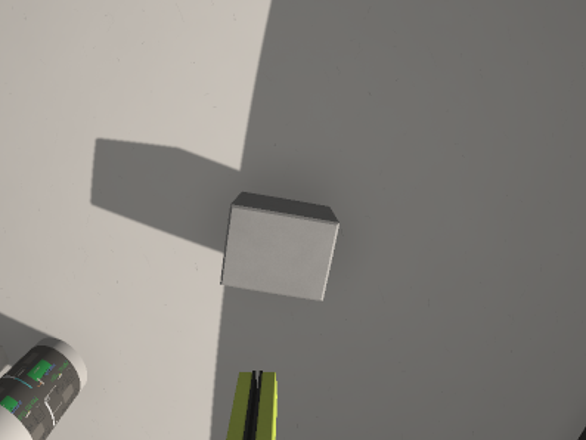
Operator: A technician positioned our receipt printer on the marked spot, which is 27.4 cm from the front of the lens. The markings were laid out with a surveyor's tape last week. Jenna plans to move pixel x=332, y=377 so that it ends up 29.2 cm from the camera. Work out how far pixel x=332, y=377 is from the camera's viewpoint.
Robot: 29.1 cm, roughly.
